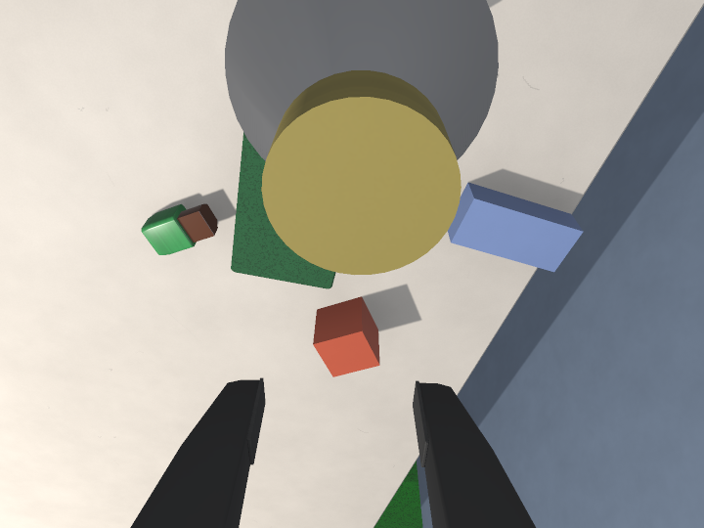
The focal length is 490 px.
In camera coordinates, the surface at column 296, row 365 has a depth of 38.1 centimeters.
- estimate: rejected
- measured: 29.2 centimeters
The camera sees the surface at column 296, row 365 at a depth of 29.2 centimeters.
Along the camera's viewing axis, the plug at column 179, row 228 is 21.9 centimeters out.
